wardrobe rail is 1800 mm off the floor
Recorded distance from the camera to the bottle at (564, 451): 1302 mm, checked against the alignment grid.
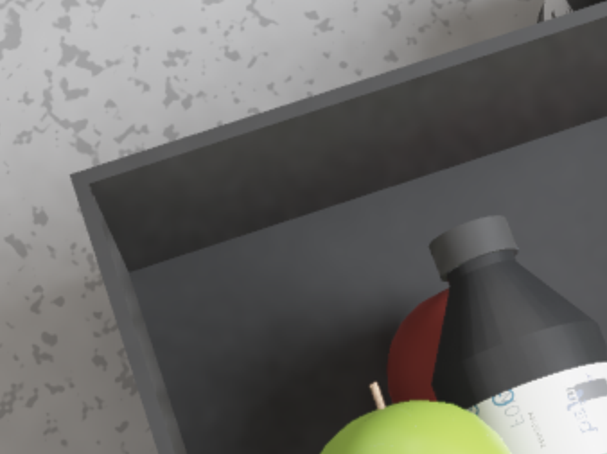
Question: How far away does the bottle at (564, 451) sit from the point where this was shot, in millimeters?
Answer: 1302 mm.

